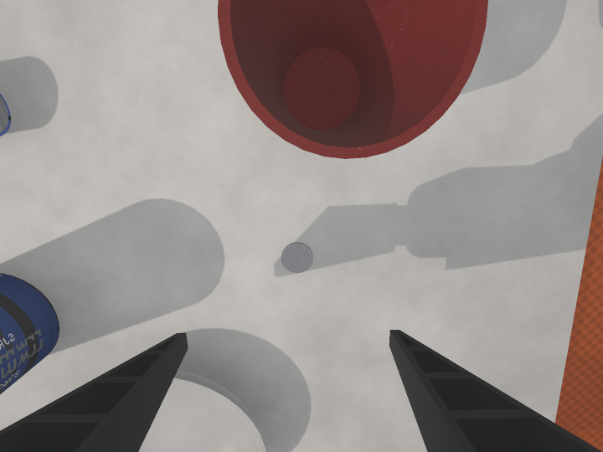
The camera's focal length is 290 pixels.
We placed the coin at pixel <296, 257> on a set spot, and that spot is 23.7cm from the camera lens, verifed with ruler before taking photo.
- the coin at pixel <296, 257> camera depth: 23.7cm
